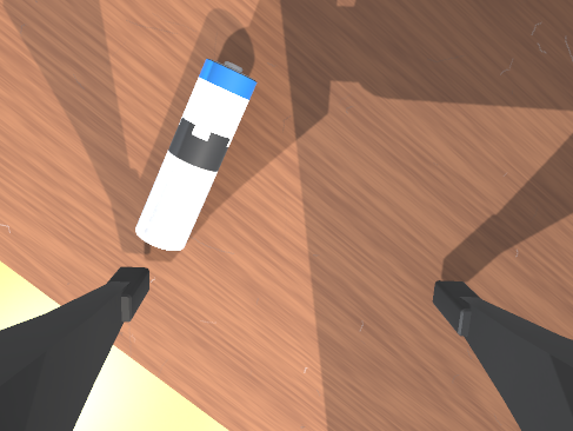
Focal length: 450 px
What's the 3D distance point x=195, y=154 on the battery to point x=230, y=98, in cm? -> 1.6
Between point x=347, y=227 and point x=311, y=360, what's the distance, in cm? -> 4.3
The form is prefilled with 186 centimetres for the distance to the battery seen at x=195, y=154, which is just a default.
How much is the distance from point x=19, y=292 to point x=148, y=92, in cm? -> 7.5
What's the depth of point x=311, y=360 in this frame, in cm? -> 14.2
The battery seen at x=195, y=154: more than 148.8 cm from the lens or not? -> nope
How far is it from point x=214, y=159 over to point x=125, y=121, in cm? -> 3
